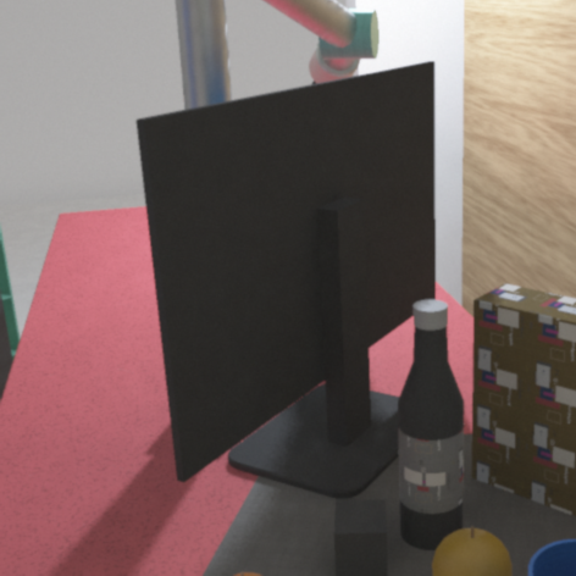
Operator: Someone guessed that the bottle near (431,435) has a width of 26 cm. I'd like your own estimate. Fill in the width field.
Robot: 5.8 cm
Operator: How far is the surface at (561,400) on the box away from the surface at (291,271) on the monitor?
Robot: 29.2 cm
